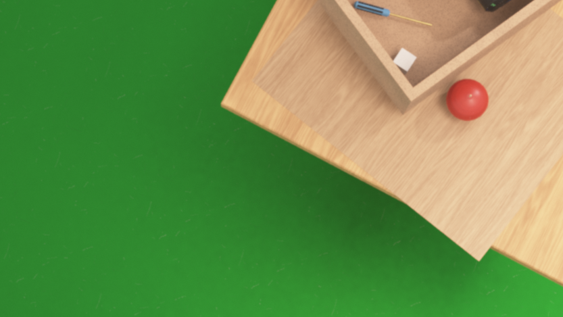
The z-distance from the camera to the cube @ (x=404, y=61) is 244 cm.
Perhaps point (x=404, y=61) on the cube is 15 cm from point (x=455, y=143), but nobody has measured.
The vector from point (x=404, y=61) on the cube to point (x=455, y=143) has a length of 14 cm.
